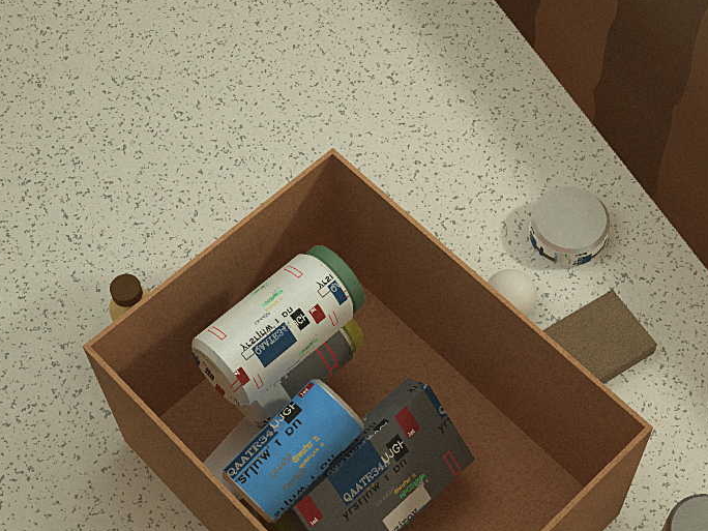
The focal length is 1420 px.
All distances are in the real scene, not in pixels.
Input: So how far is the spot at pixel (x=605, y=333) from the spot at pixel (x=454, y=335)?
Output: about 0.17 meters
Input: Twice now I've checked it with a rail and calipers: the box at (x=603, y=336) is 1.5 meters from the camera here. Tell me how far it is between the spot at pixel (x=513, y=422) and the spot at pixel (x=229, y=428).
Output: about 0.3 meters
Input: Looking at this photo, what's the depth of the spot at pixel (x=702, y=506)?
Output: about 1.31 meters
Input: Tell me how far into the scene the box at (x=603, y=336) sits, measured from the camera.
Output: 1.5 meters
